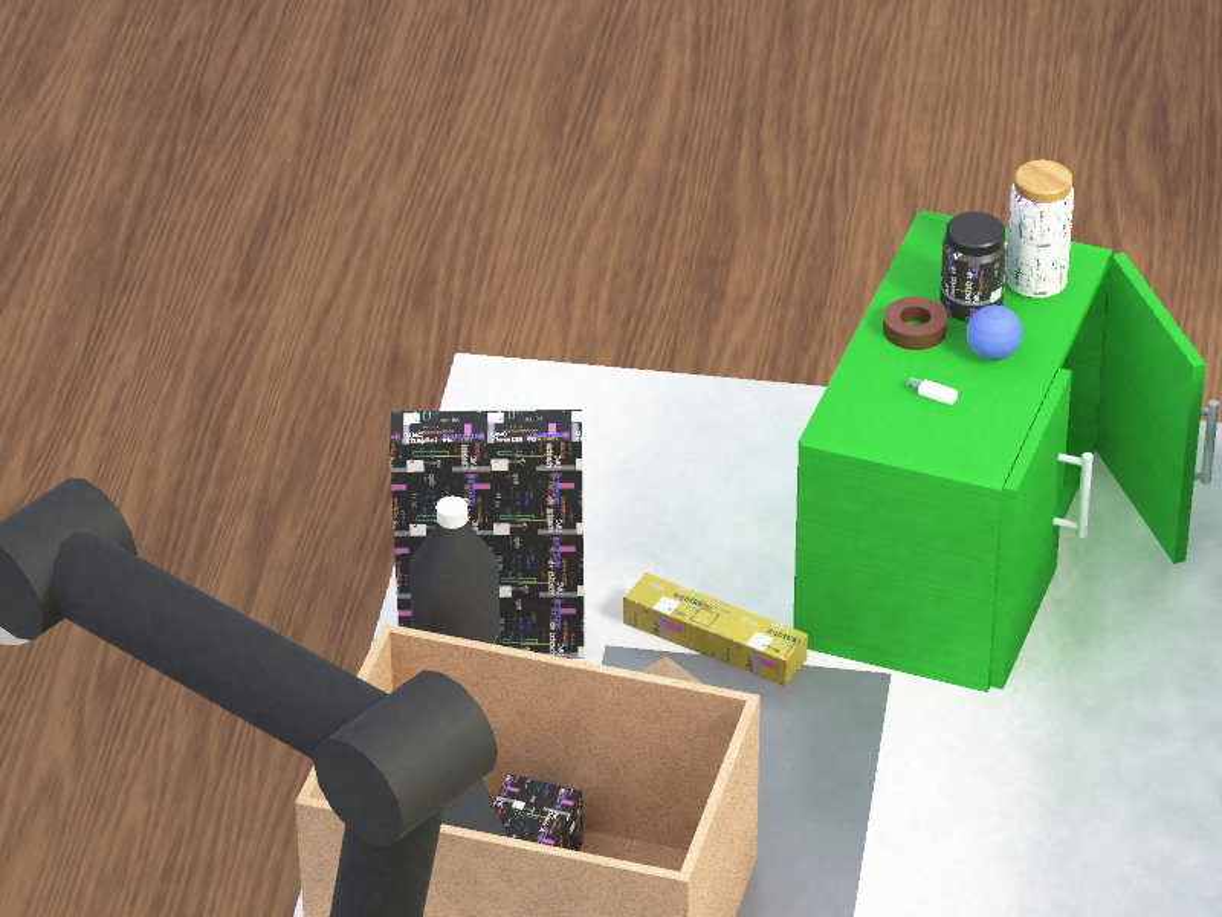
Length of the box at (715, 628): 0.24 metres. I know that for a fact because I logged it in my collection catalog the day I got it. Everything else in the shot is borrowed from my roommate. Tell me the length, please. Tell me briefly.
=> 0.24 metres, going by the figure you gave.
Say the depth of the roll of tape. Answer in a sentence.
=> That's 5.49 metres.
